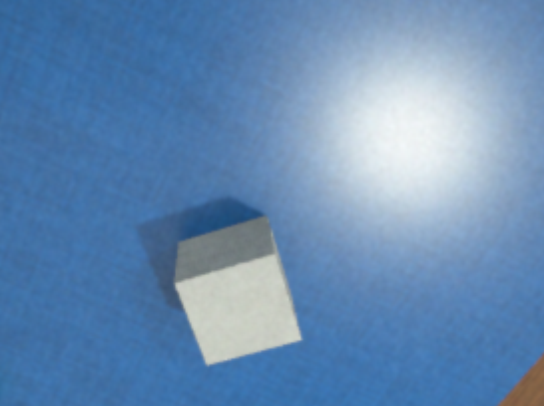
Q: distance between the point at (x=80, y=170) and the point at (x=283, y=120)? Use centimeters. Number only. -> 9.1
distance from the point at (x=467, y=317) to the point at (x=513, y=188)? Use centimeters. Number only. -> 6.7
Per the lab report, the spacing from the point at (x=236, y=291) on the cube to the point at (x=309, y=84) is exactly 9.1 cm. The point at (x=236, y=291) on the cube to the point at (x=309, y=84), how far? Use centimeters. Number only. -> 9.1
